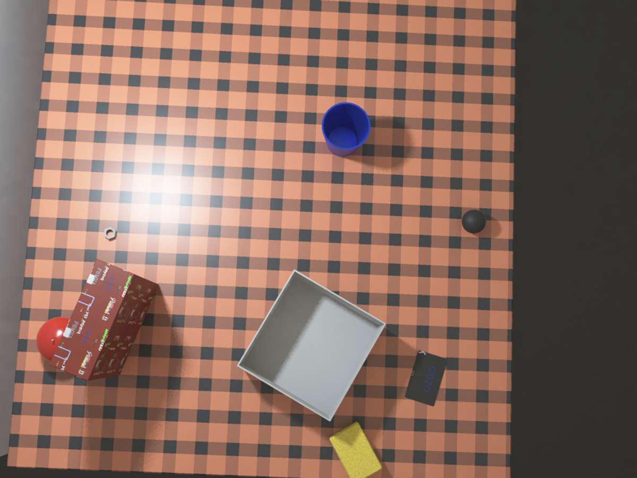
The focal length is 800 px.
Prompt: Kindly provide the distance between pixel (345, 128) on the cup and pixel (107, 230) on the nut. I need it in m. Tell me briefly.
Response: Around 0.461 m, point to point.

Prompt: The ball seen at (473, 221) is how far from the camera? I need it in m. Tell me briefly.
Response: Roughly 1.397 m.

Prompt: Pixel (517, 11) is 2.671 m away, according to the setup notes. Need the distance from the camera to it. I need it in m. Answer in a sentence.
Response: It's 2.671 m.

